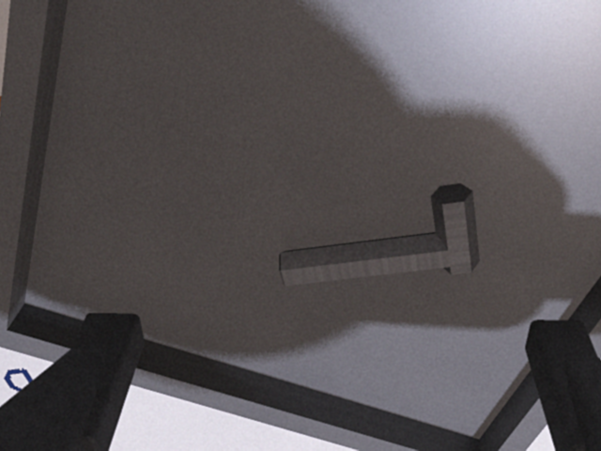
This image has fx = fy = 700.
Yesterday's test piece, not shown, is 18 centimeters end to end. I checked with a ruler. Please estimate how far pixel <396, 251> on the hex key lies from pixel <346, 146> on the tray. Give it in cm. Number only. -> 2.2
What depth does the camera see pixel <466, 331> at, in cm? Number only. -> 14.4
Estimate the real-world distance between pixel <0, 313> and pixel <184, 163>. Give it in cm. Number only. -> 5
